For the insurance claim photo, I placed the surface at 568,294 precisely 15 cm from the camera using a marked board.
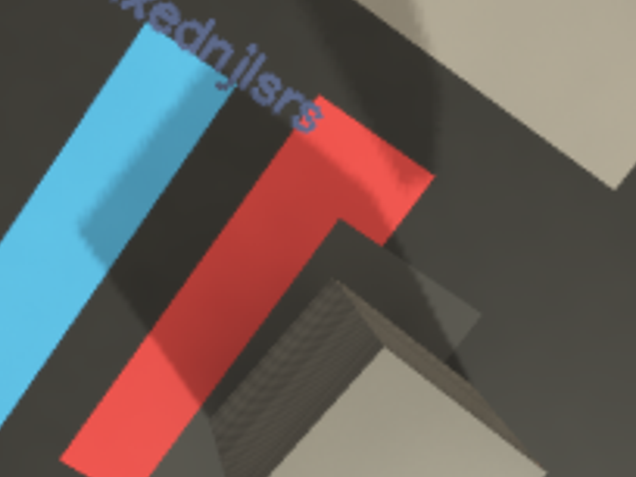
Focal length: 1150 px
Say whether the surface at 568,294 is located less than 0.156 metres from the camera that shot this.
Yes.

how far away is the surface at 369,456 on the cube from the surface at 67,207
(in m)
About 0.045 metres.

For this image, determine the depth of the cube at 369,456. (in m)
About 0.123 metres.

